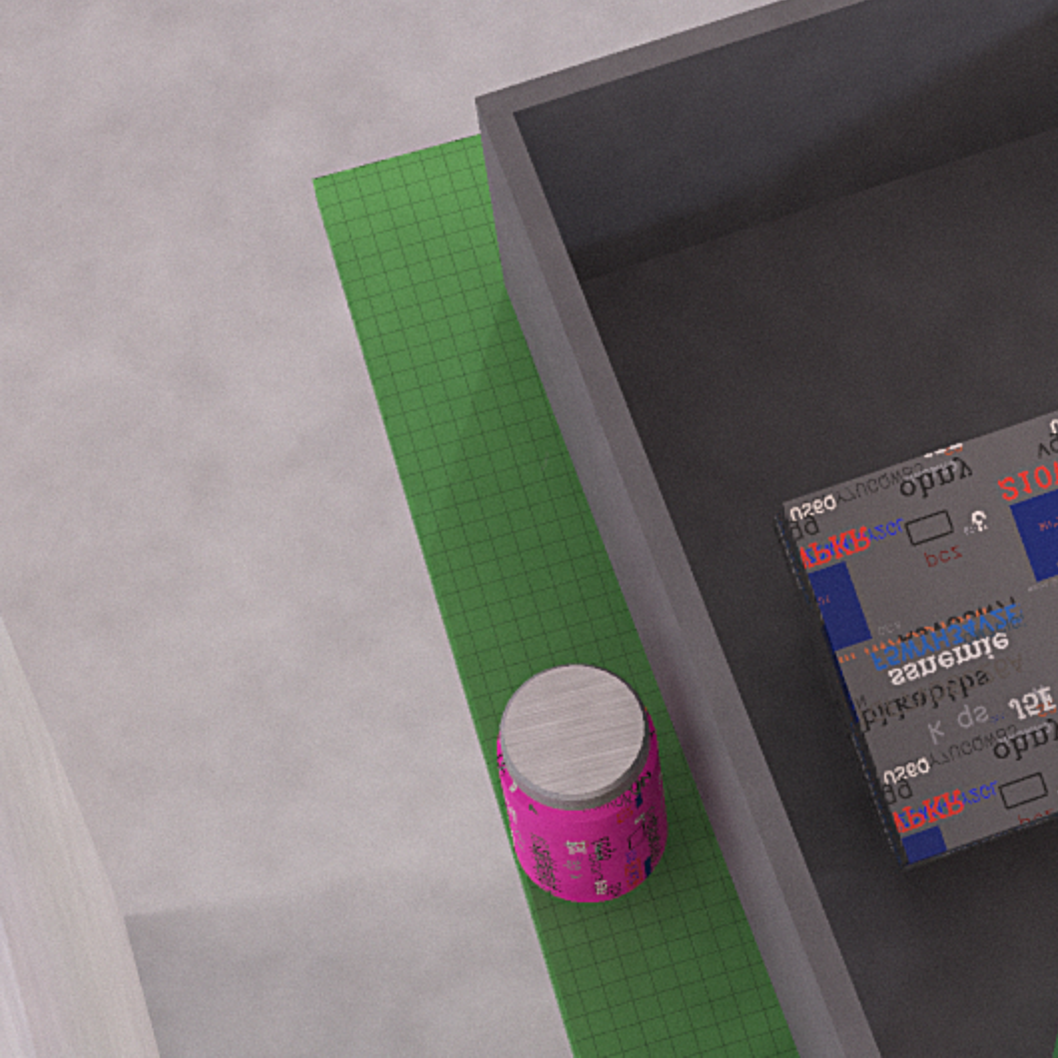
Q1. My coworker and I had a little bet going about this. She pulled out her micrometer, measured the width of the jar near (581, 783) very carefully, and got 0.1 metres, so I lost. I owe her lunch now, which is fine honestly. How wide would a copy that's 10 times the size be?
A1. 1 metre

